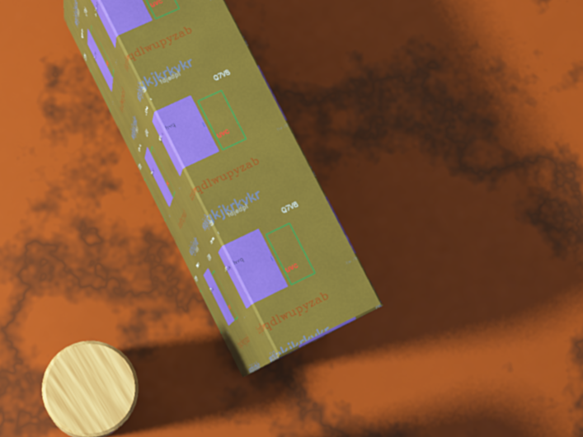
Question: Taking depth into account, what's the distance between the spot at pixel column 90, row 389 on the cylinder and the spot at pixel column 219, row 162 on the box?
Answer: 3.7 in

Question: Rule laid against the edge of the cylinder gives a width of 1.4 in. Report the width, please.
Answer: 1.4 in

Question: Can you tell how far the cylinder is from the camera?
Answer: 17.7 in

